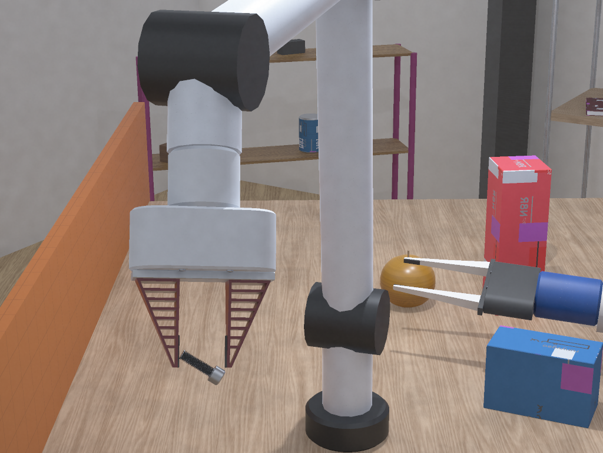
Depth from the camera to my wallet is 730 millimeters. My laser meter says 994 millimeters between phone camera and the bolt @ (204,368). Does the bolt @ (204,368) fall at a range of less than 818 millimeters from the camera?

Nope.

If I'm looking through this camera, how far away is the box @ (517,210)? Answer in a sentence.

The box @ (517,210) is at a depth of 1885 millimeters.

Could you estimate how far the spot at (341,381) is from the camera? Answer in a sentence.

Seen from the camera, the spot at (341,381) lies at a depth of 1502 millimeters.

